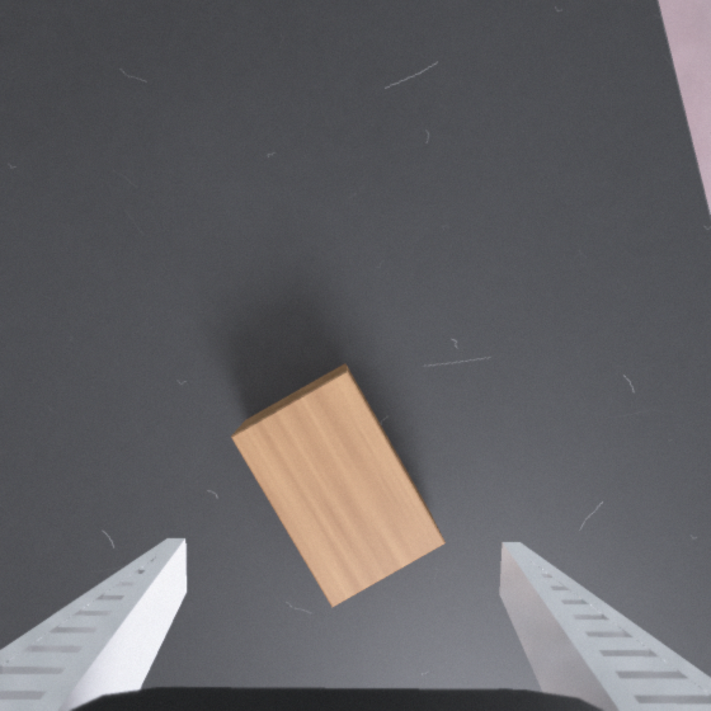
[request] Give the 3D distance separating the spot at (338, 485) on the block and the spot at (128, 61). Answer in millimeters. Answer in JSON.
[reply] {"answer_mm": 168}
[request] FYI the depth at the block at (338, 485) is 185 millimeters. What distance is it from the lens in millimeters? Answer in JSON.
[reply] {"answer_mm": 185}
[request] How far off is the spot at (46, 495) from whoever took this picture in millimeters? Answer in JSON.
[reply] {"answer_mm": 213}
